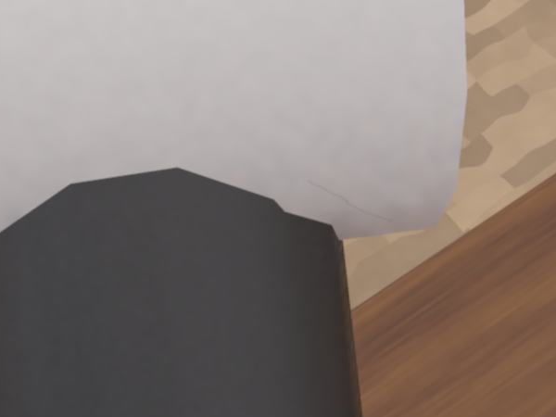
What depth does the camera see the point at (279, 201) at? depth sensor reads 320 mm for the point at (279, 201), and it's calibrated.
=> 320 mm.
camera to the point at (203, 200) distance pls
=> 313 mm.
